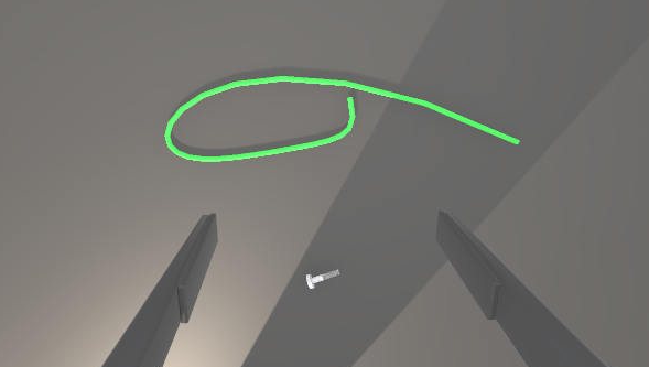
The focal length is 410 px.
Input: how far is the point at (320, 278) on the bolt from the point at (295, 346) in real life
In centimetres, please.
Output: 6.6
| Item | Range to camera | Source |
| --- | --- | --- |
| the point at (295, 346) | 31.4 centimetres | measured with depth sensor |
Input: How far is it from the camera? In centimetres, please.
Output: 31.4
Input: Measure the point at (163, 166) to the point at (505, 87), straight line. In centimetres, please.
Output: 22
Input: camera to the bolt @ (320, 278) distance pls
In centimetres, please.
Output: 28.6
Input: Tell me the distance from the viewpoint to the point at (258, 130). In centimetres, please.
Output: 25.2
